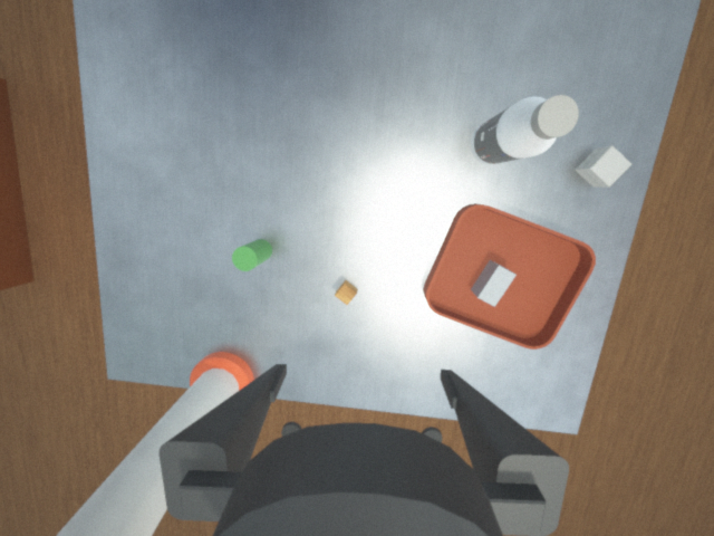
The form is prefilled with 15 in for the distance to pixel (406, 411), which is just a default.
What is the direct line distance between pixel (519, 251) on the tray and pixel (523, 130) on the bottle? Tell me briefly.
Just about 7.5 in.

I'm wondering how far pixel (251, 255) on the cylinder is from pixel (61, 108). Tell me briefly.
Straight line: 47.5 in.

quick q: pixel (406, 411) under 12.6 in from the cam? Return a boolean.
false

